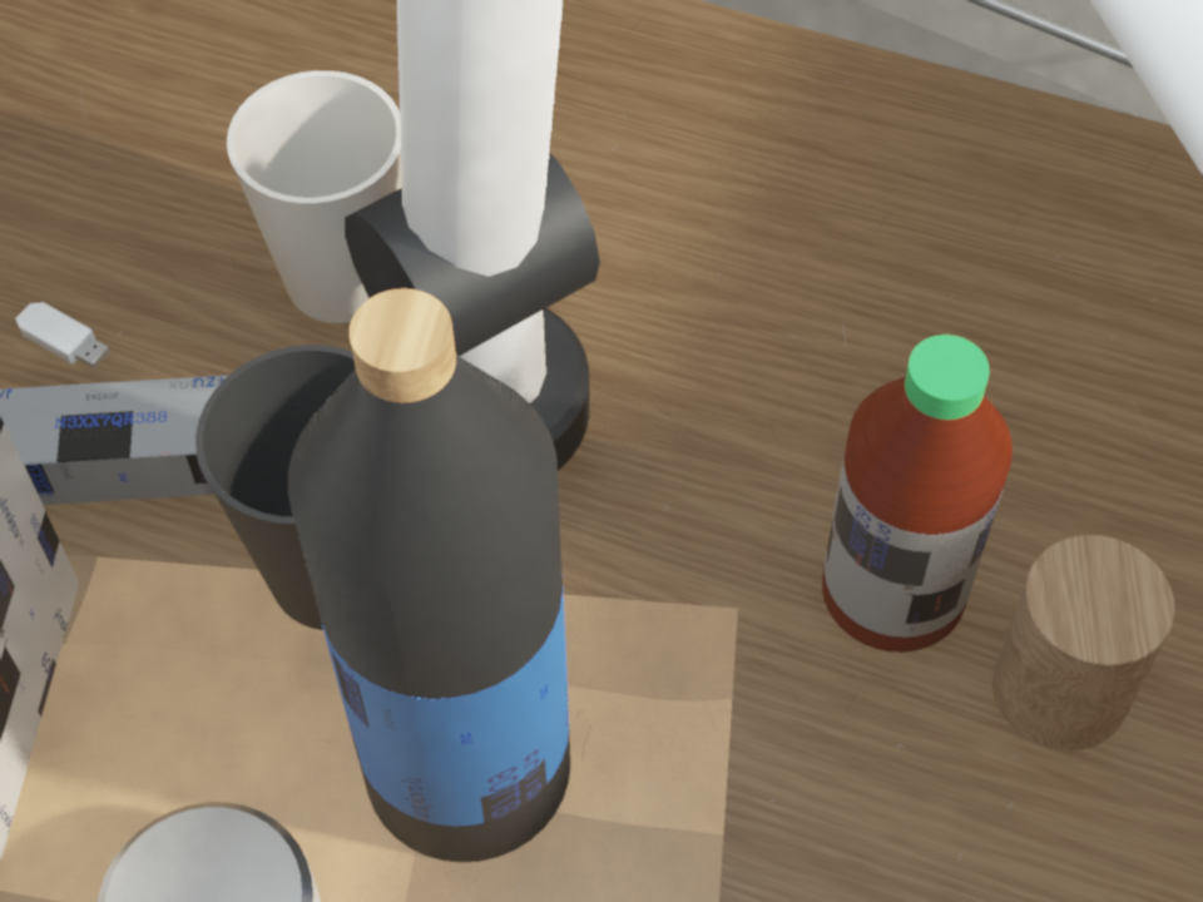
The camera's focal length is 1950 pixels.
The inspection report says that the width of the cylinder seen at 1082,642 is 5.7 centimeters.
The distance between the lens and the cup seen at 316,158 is 94.2 centimeters.
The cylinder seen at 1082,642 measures 5.7 centimeters across.
